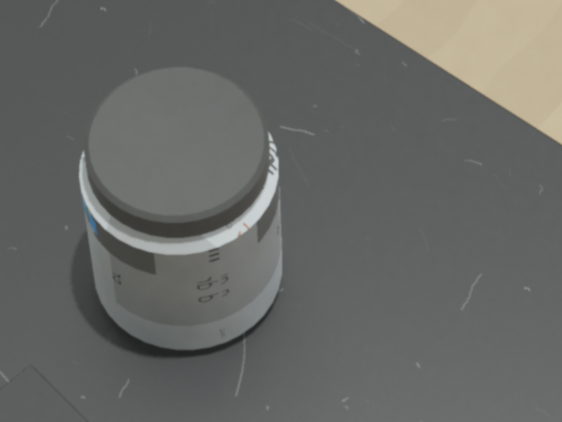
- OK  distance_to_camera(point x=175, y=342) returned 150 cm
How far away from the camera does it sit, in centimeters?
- The camera is 150 cm from point x=175, y=342.
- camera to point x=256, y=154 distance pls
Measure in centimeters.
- 142.2 cm from the camera.
